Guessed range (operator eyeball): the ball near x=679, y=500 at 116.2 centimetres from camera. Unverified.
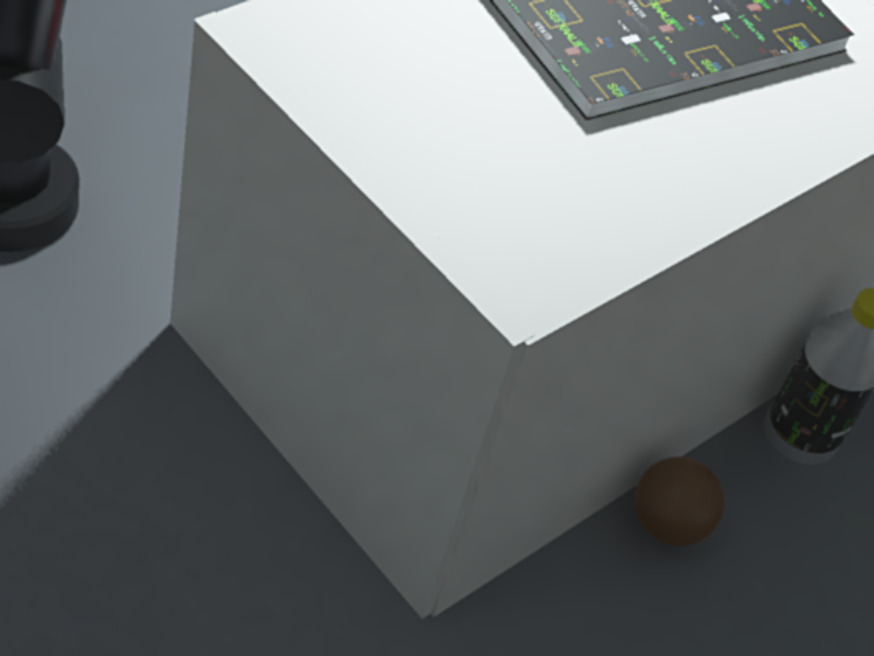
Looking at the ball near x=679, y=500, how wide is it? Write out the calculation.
Distance from the camera ≈ 118.4 cm
Edge pixels: (635, 501), (724, 501)
Apparent size = 724 − 635 = 89 px
Focal length ≈ 1610 px
Actual size = distance from the camera × apparent size ÷ focal length = 118.4 × 89 ÷ 1610 = 6.5 cm
